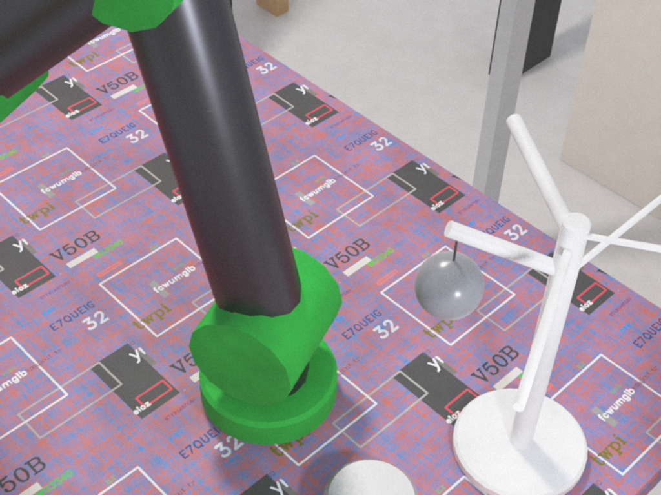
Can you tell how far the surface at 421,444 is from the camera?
Approx. 1043 mm.
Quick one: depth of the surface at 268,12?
Approx. 3204 mm.
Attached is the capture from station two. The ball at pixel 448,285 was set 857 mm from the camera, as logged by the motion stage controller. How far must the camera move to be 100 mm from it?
757 mm.
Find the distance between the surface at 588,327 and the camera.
Approx. 1155 mm.
